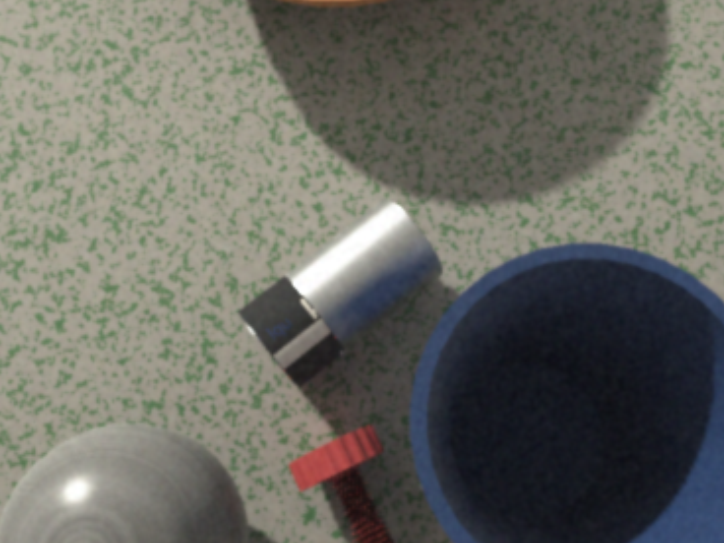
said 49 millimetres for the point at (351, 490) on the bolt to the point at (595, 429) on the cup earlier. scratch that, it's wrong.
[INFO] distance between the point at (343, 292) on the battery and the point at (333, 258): 9 millimetres
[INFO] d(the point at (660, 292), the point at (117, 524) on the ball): 118 millimetres
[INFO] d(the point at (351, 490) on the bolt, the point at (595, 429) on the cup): 68 millimetres
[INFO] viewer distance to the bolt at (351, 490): 203 millimetres
